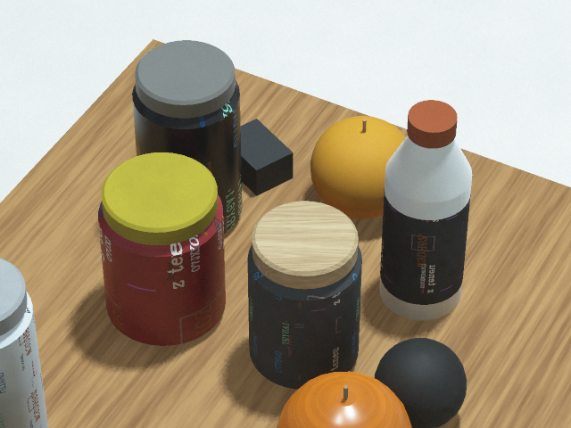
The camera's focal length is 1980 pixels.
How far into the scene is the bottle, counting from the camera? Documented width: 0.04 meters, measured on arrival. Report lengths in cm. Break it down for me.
Actual size = 4.0 cm (as stated)
Edges: (384, 207), (468, 212)
Apparent size = √((468 - 384)² + (212 - 207)²) = 84 px
Depth = focal length · actual size / apparent size = 1980 · 4.0 / 84 = 94.3 cm
